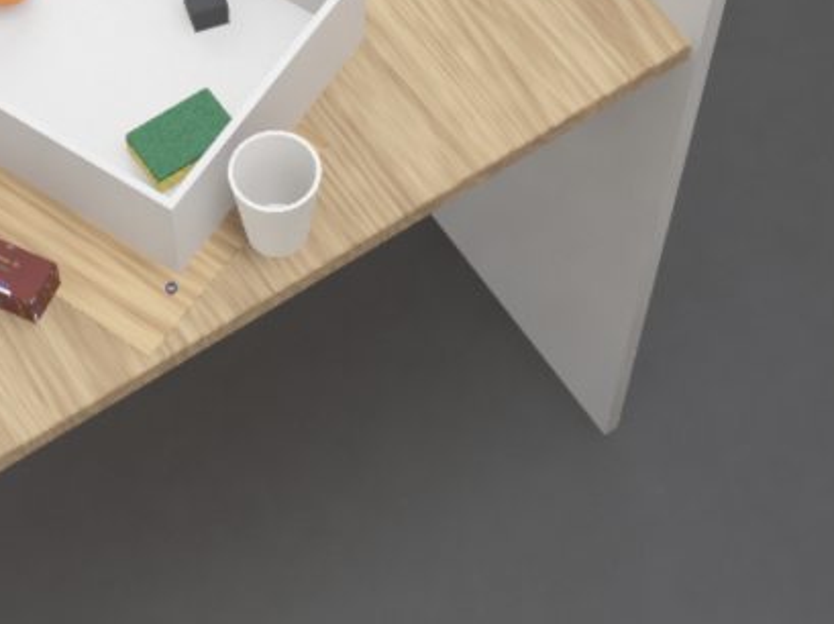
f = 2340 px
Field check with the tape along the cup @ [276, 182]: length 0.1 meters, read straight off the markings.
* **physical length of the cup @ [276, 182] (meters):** 0.1
